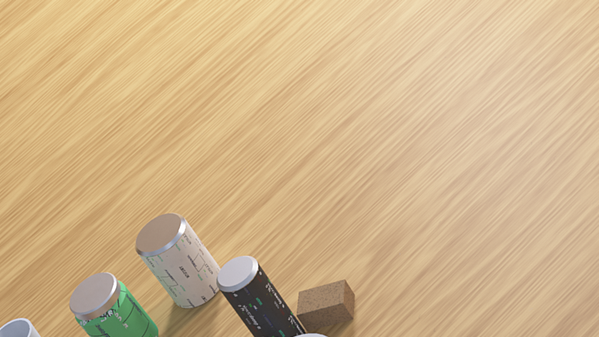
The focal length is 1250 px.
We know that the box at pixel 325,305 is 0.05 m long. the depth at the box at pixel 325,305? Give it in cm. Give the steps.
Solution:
Actual size = 5.0 cm (as stated)
Edge pixels: (296, 312), (354, 298)
Size in pixels = √((354 − 296)² + (312 − 298)²) = 60 px
Depth = focal length × actual size / size in pixels = 1250 × 5.0 / 60 = 104.2 cm
